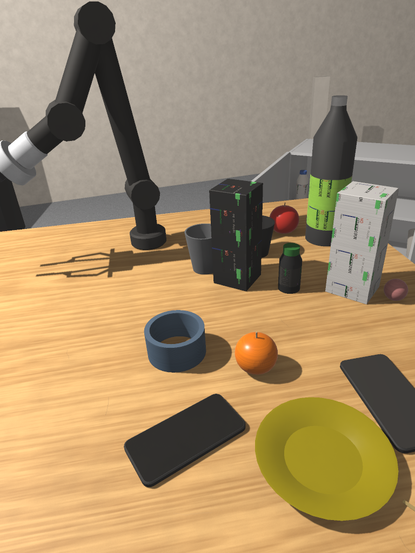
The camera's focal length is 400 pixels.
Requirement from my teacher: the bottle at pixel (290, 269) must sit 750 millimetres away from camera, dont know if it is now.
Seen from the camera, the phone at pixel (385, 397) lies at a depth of 530 millimetres.
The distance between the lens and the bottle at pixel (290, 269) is 737 millimetres.
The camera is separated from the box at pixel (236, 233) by 724 millimetres.
